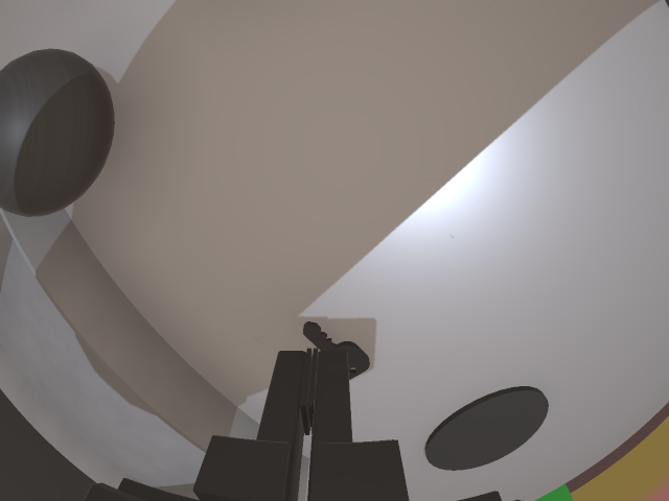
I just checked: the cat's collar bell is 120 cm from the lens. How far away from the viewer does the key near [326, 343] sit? roughly 13.1 cm
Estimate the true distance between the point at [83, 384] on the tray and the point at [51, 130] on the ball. roughly 20.8 cm
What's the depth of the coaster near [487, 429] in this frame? roughly 15.4 cm
